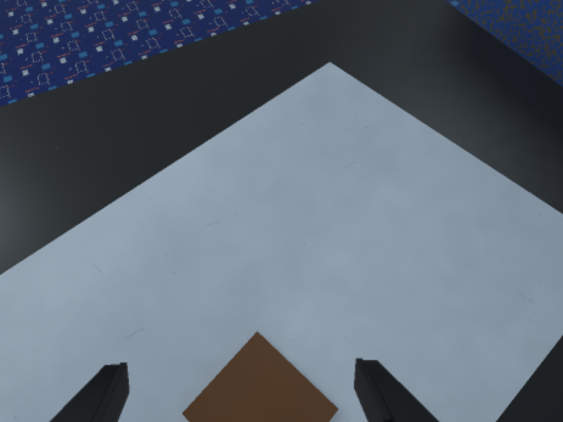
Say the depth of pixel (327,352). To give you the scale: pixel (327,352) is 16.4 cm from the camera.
16.4 cm

